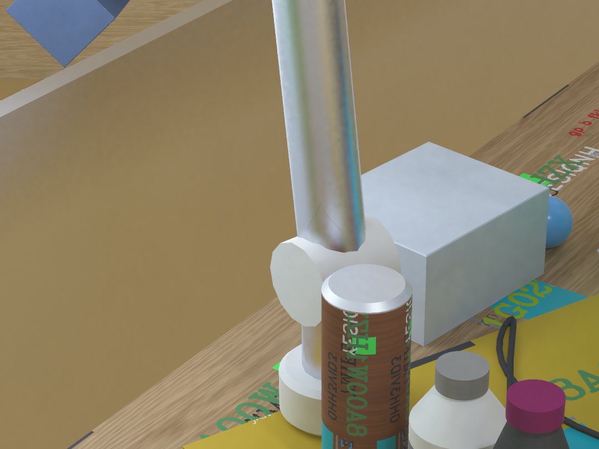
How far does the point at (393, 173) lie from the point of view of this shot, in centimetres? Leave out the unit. 127.1
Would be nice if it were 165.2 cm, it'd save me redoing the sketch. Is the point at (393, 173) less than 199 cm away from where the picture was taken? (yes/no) Yes.
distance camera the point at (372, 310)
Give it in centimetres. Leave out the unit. 98.8
